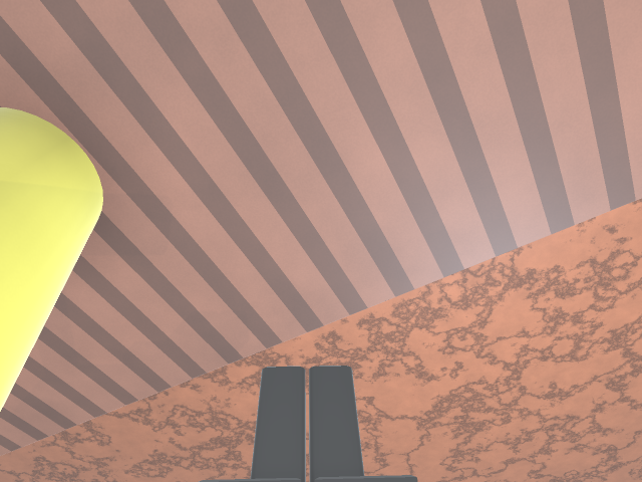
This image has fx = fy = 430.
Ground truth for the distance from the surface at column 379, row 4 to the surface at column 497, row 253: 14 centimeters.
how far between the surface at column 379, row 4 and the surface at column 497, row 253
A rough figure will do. 14 centimeters
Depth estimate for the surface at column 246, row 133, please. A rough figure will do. 20 centimeters
